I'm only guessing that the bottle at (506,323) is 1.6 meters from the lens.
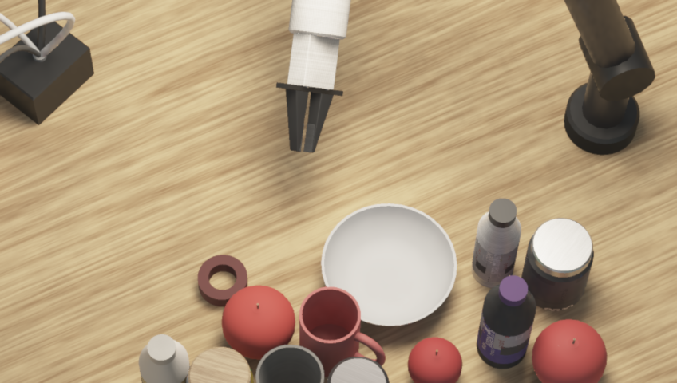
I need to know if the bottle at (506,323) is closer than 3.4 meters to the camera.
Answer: Yes
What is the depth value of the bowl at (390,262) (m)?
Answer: Around 2.4 meters
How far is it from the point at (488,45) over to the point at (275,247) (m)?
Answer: Around 0.4 meters
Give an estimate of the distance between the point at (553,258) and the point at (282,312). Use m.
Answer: Around 0.3 meters
